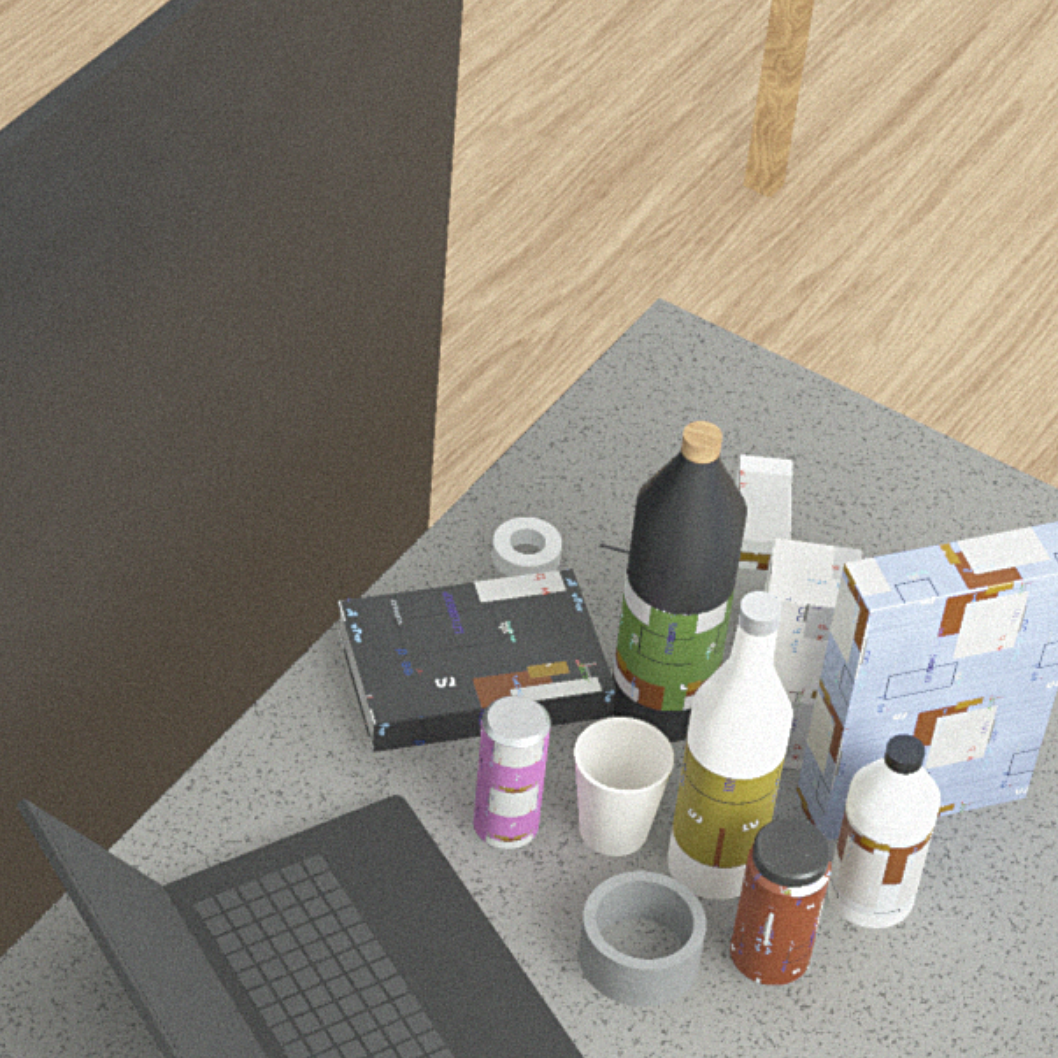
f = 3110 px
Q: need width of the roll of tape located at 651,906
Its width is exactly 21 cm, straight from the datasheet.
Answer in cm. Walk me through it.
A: Physical span = 21.0 cm, as given
So the width is 21.0 cm.
